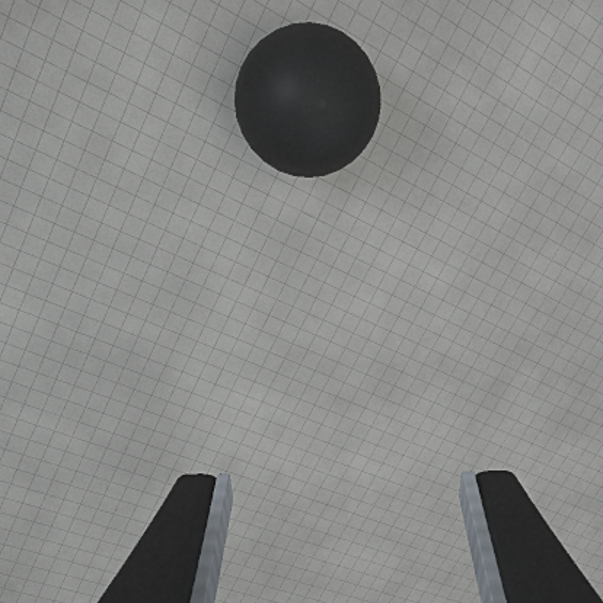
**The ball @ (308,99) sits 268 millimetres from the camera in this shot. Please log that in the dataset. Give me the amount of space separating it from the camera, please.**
268 millimetres

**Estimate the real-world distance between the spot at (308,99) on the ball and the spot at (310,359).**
158 millimetres

